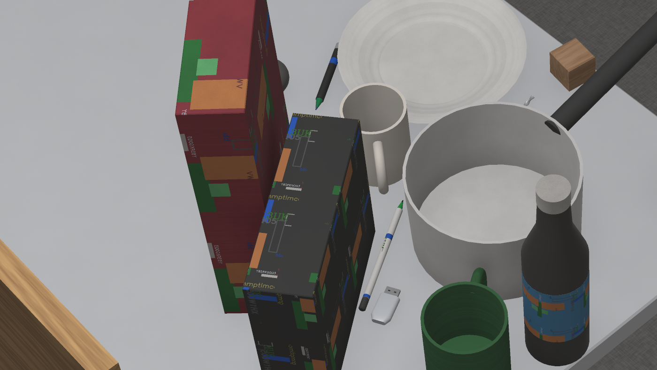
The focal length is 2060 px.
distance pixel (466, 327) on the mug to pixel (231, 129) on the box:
0.32 metres
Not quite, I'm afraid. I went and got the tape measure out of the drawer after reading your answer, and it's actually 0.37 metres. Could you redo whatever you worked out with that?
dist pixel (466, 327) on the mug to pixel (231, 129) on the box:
0.37 metres
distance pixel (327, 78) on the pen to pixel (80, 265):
0.37 metres
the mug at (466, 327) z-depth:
2.2 metres
